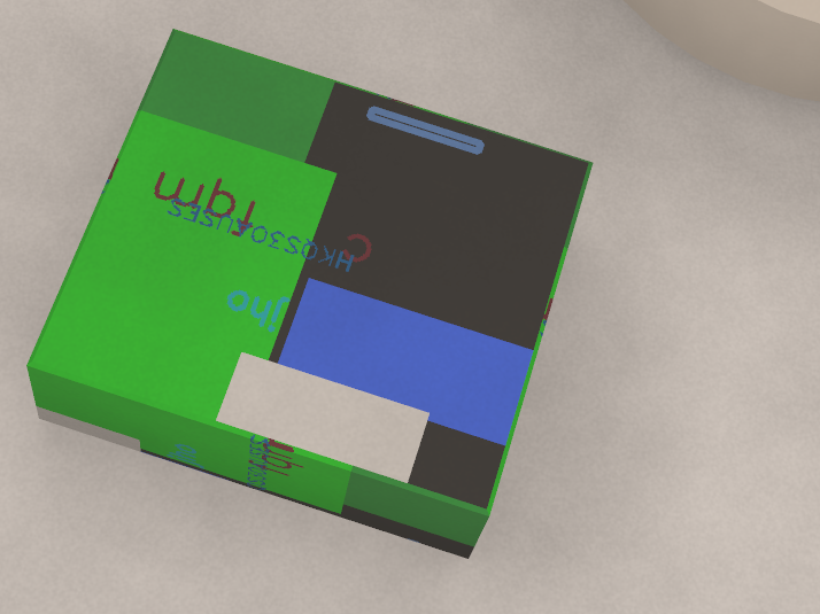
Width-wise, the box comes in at 7.9 centimetres.
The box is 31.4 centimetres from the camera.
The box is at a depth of 31.4 centimetres.
